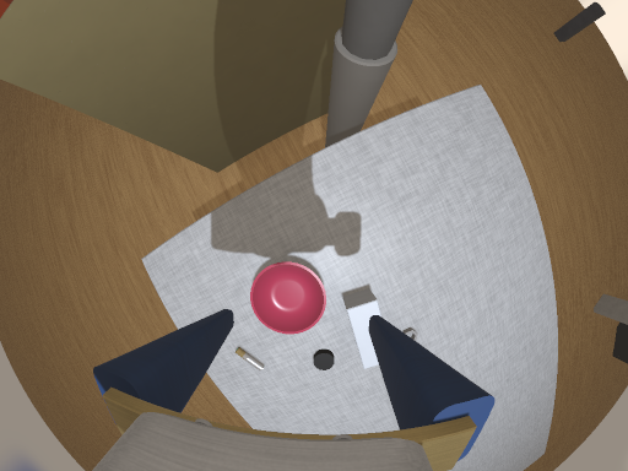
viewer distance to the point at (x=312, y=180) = 11.8 in.
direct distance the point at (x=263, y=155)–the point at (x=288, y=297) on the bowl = 30.1 in.
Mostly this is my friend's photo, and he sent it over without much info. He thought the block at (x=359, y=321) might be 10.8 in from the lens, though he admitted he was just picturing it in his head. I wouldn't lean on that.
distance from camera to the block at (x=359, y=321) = 10.2 in.
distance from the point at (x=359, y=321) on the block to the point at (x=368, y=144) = 8.4 in.
